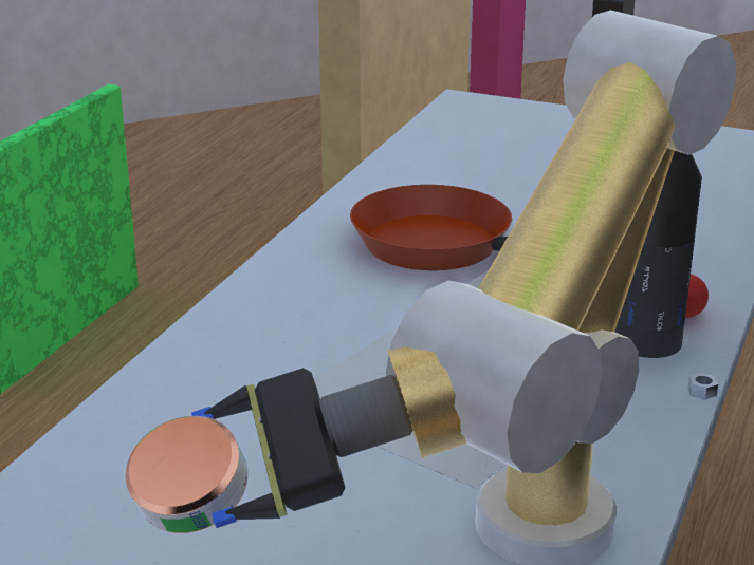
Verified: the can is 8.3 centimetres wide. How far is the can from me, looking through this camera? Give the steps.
Real size ≈ 8.3 cm, as given
Edges: (134, 500), (239, 448)
Apparent size = √((239 - 134)² + (500 - 448)²) = 117 px
Focal length ≈ 1360 px
Distance from the camera = focal length · real size / apparent size = 1360 · 8.3 / 117 = 96.5 cm
